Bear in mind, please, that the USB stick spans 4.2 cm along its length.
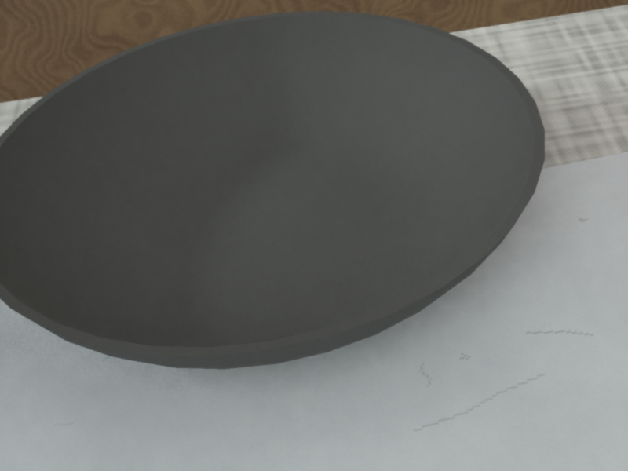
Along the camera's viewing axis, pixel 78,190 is 35.8 cm out.
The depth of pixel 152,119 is 38.2 cm.
